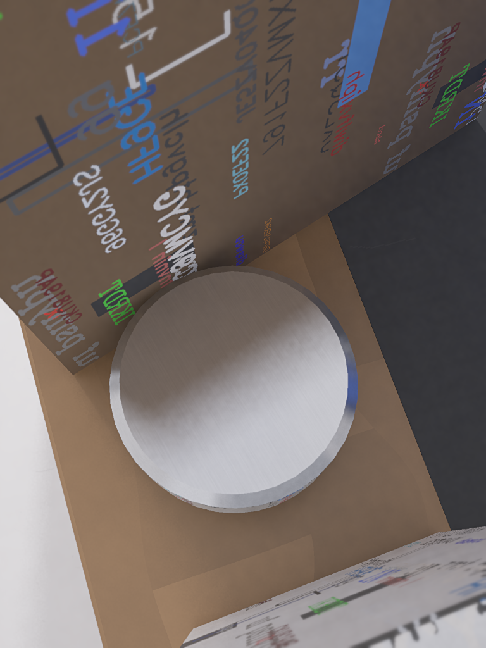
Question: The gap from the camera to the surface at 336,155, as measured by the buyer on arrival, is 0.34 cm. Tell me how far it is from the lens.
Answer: 0.34 cm can't be right. It looks like about 24.6 cm.

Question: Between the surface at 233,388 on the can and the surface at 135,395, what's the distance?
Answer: around 3.3 cm

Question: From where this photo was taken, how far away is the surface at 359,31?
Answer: around 18.6 cm

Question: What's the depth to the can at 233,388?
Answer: around 23.2 cm

